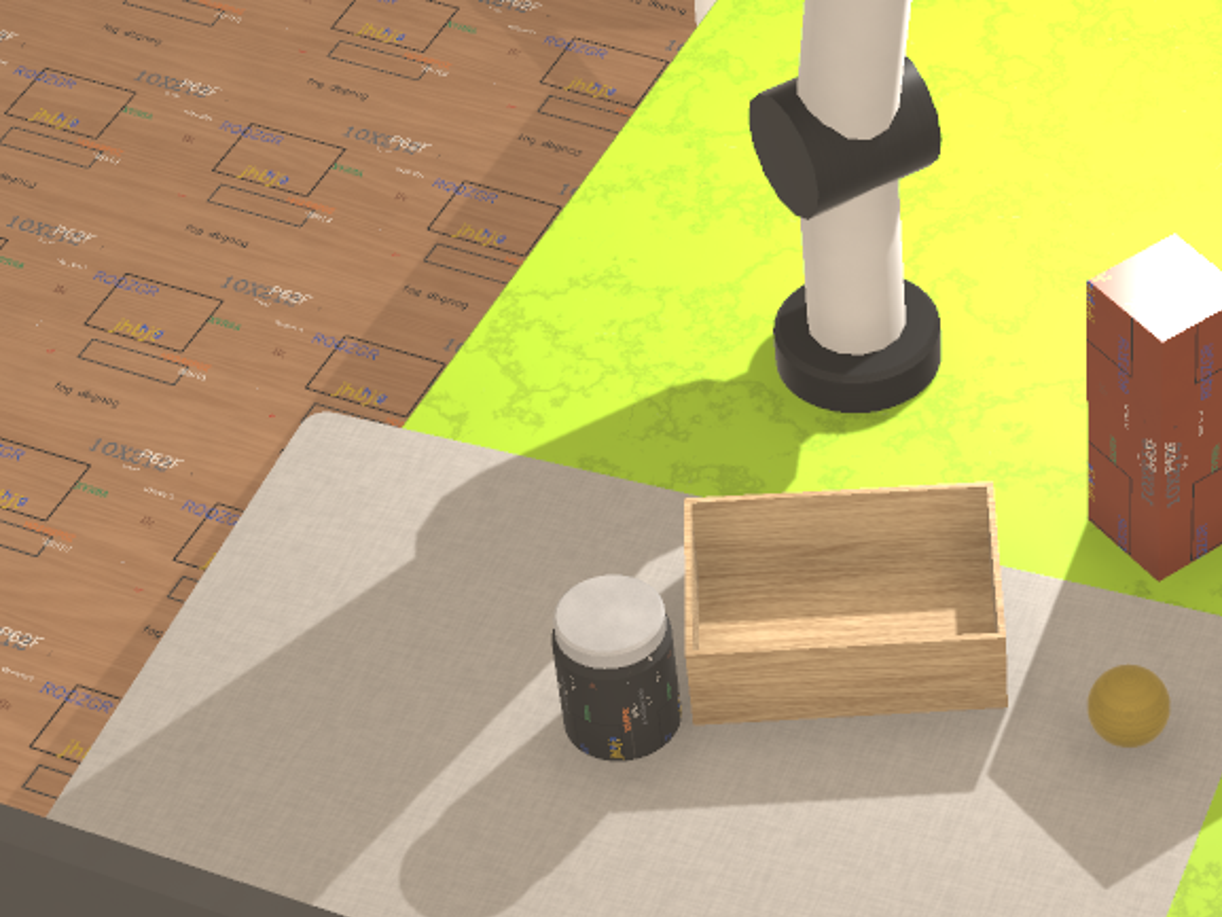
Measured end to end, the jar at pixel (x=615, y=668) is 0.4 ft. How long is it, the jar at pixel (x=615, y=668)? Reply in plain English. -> The longest visible dimension of the jar at pixel (x=615, y=668) is 0.4 ft.
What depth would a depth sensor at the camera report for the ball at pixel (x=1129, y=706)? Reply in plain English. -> The range from the camera to the ball at pixel (x=1129, y=706) is 8.4 ft.
